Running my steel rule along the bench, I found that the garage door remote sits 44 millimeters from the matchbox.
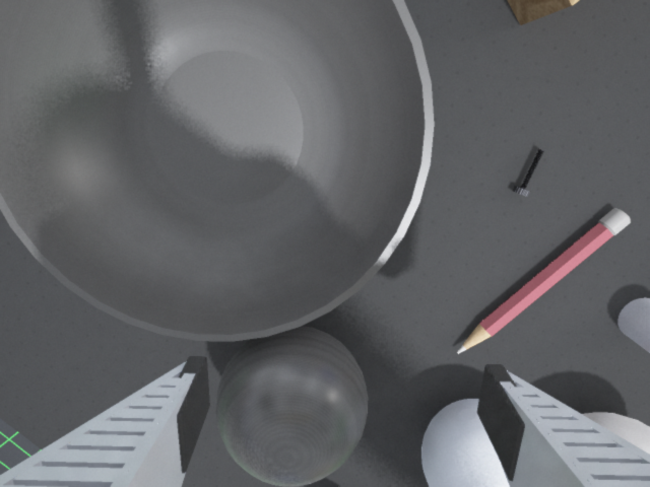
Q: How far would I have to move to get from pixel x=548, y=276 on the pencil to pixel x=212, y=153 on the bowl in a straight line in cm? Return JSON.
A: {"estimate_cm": 16.5}
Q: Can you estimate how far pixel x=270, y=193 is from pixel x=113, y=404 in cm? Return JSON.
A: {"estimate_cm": 14.4}
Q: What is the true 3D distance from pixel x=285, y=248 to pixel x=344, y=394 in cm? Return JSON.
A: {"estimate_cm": 6.6}
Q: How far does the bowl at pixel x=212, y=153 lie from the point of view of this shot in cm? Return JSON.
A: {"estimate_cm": 19.2}
